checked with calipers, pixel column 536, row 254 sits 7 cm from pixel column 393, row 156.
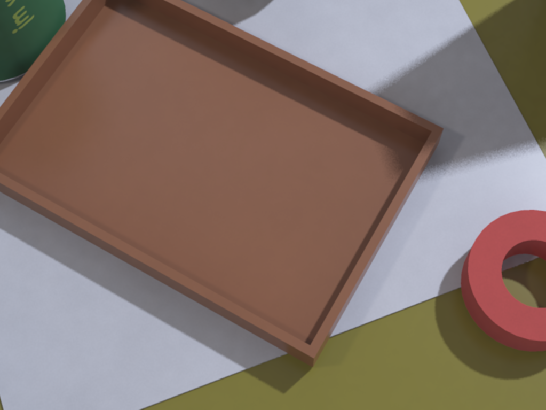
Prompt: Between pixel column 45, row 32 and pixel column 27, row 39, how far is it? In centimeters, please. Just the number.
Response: 1.1

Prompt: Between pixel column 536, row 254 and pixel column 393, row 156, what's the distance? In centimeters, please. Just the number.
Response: 7

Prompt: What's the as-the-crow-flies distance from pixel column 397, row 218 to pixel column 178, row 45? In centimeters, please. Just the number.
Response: 12.3

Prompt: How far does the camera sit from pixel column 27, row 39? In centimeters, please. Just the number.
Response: 39.1

